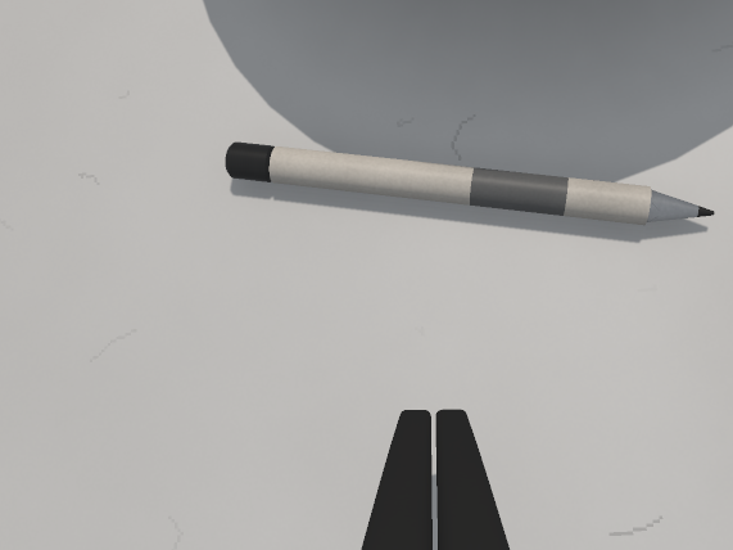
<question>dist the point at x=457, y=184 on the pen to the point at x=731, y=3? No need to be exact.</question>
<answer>Approximately 3 inches.</answer>
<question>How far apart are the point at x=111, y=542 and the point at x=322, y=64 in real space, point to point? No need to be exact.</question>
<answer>They're about 5 inches apart.</answer>
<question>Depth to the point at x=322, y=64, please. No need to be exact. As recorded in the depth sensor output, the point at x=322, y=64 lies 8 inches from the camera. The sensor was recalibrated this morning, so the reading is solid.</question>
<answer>Depth: 8 inches.</answer>
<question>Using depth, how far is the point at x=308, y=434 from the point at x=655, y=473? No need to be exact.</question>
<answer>3 inches</answer>
